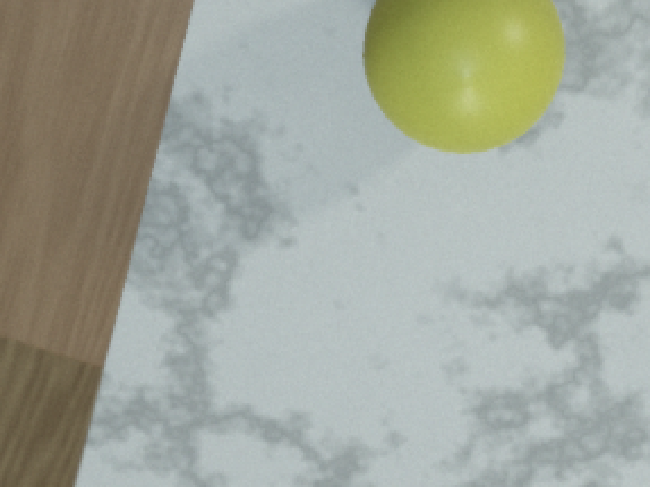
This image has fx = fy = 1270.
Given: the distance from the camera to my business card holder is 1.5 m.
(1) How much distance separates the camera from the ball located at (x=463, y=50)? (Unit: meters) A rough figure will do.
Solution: around 0.33 m
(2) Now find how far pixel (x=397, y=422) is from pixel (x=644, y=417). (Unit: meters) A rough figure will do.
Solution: around 0.09 m
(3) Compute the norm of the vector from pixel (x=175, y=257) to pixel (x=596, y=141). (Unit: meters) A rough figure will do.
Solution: around 0.14 m
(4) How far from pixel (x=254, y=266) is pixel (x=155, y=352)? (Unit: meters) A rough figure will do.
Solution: around 0.05 m
